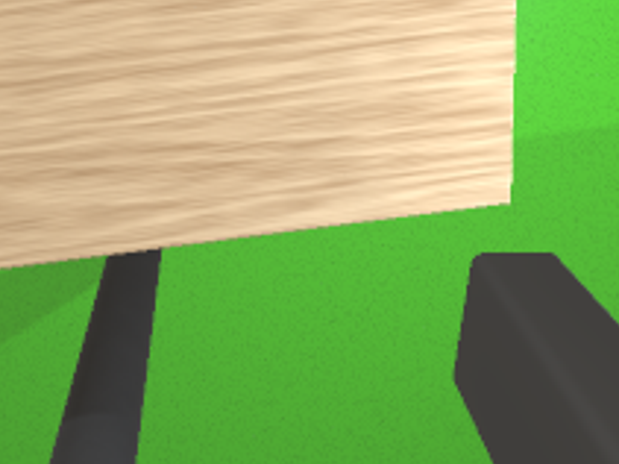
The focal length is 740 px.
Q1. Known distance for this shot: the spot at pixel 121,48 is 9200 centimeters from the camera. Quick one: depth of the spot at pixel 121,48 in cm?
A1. About 44.6 centimeters, going by the photo. Is 9200 centimeters a typo?

